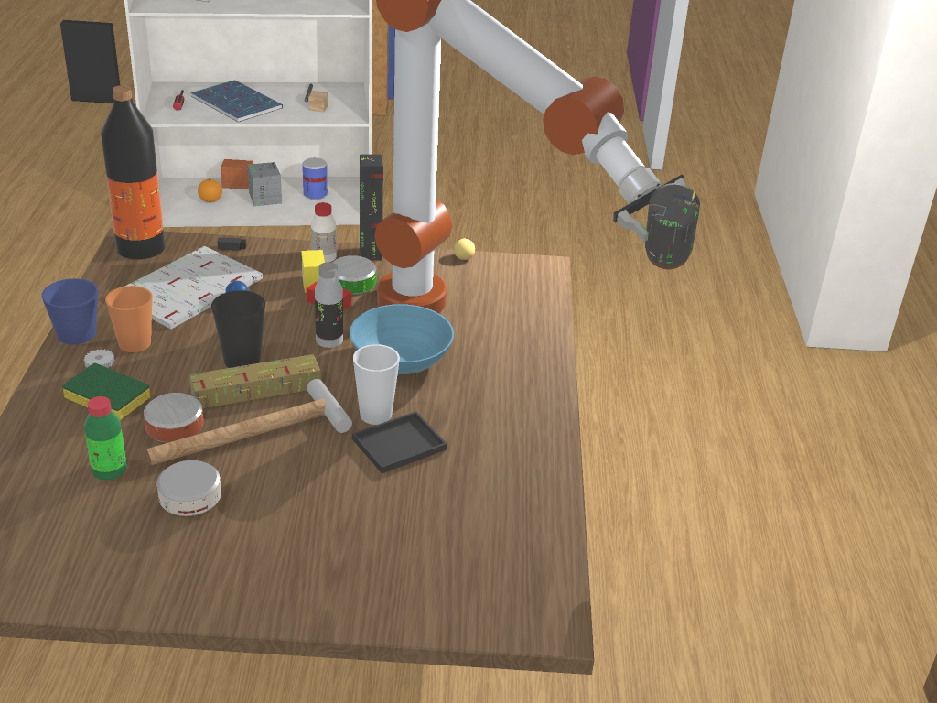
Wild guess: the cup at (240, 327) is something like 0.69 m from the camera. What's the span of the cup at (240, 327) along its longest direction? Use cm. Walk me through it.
Distance ≈ 191.4 cm
Opposite edges: (236, 291), (247, 364)
Span in the image = √((247 - 236)² + (364 - 291)²) = 74 px
Focal length ≈ 1200 px
Physical span = distance × span in the image / focal length = 191.4 × 74 / 1200 = 11.8 cm
